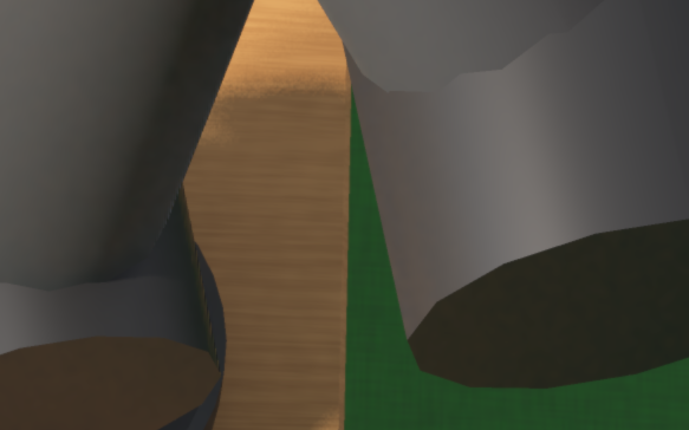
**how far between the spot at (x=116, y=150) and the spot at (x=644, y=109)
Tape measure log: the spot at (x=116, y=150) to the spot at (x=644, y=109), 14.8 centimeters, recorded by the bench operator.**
14.8 centimeters

